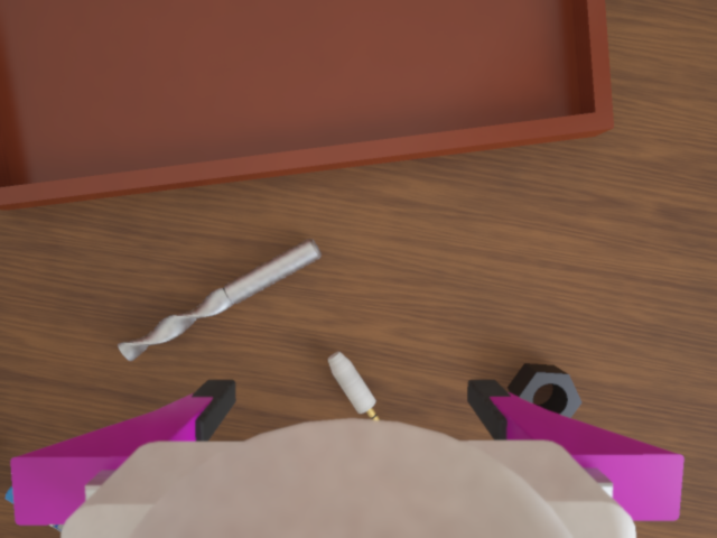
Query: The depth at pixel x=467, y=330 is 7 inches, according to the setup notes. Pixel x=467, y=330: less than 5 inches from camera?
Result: Nope
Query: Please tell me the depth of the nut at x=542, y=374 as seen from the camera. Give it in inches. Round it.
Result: 7 inches
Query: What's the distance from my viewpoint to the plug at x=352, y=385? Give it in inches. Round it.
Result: 7 inches
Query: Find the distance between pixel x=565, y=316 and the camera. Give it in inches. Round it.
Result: 7 inches
